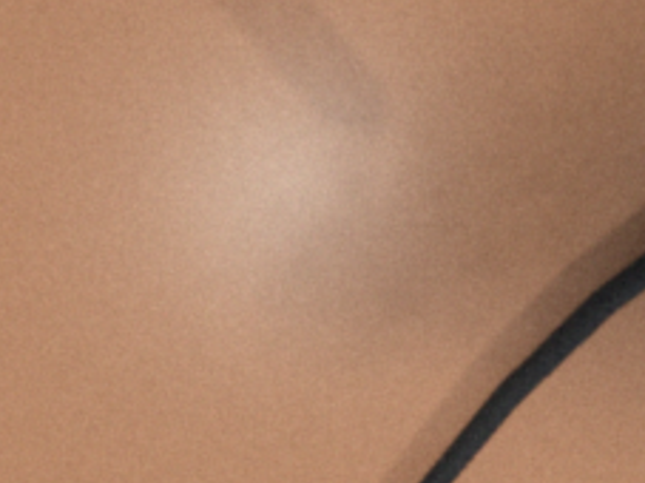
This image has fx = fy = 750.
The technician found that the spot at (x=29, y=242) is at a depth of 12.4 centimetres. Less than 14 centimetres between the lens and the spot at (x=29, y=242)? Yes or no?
Yes
